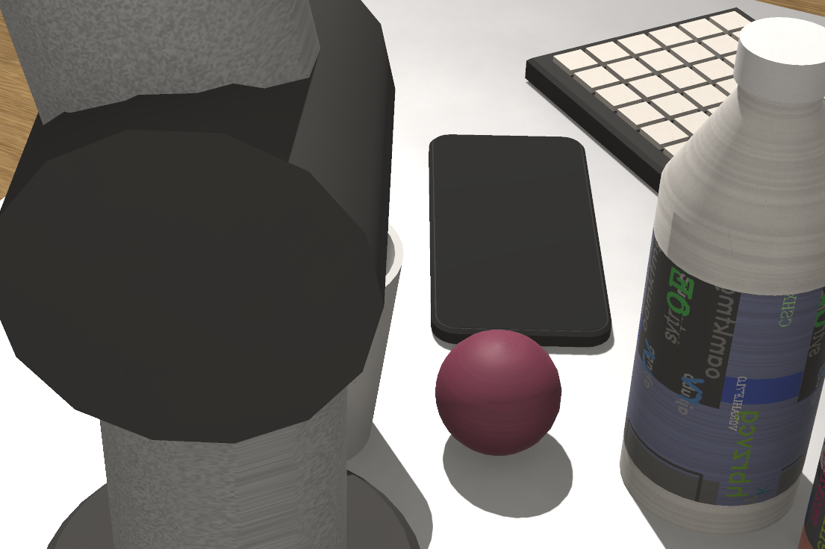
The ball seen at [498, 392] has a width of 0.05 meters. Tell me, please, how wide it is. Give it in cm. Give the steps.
True size = 5.0 cm (from the question)
Answer: 5.0 cm
